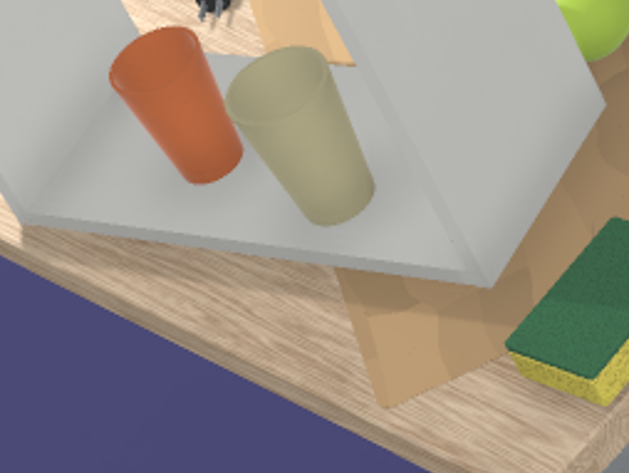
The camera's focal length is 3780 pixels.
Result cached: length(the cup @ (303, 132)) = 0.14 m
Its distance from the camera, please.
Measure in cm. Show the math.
Actual span ≈ 14.0 cm (as stated)
Opposite edges: (262, 58), (344, 222)
Span in pixels = √((344 - 262)² + (222 - 58)²) = 183 px
Distance from the camera = focal length · actual span / span in pixels = 3780 · 14.0 / 183 = 289.2 cm
